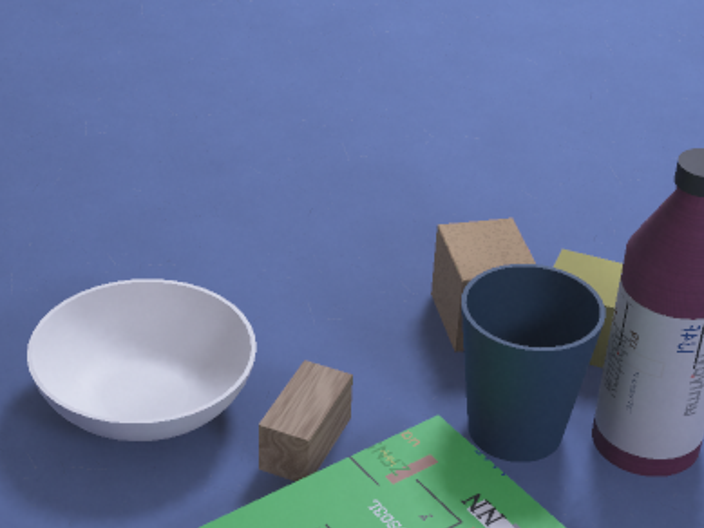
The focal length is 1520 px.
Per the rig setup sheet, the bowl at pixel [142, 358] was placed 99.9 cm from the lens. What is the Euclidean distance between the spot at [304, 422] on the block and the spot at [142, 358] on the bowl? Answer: Approximately 14.8 cm.
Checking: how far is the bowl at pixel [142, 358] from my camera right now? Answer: 99.9 cm.
